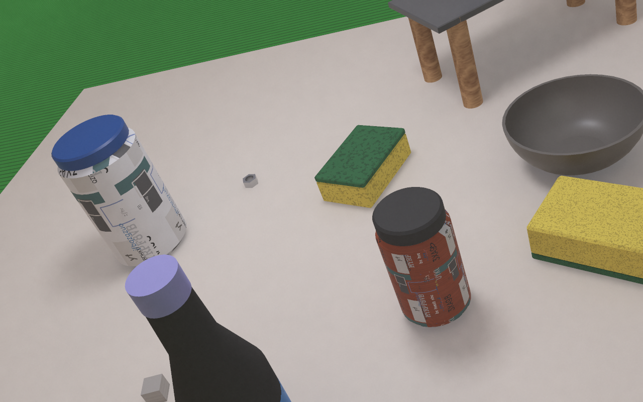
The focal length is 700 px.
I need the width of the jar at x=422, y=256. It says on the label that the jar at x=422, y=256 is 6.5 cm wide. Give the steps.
Actual size ≈ 6.5 cm, as given
There's nothing to calculate: the width is 6.5 cm.
